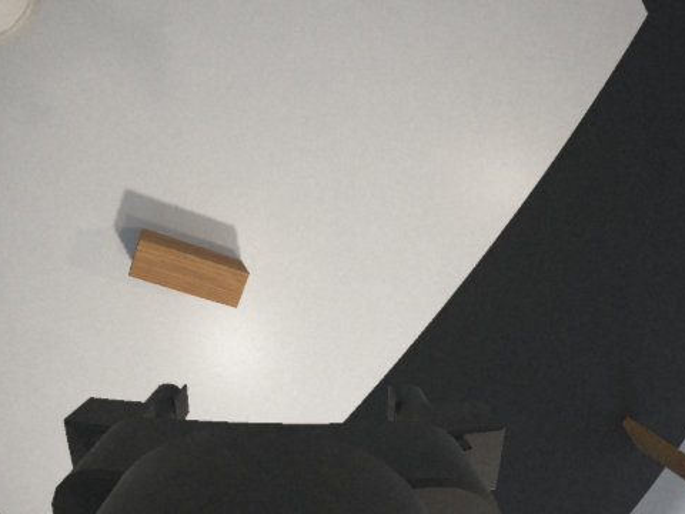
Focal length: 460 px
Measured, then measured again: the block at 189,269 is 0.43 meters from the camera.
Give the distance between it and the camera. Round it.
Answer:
0.43 meters
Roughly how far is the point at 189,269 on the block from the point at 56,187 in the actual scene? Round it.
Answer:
0.17 meters
